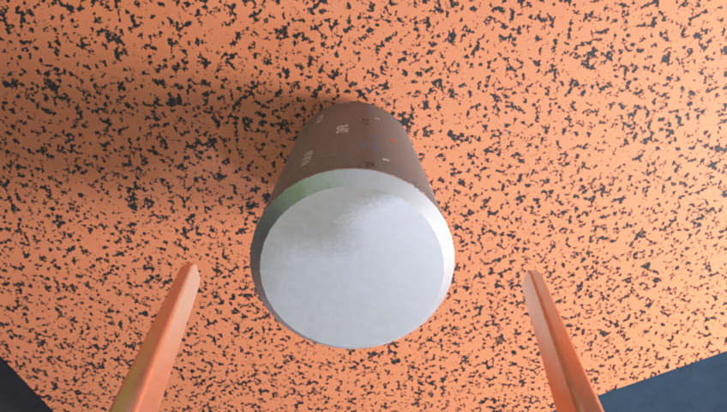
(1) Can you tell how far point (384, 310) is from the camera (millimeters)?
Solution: 154 mm
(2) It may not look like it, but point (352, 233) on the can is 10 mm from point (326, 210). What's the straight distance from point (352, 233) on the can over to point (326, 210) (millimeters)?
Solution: 10 mm
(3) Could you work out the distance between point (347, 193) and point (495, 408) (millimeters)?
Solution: 238 mm
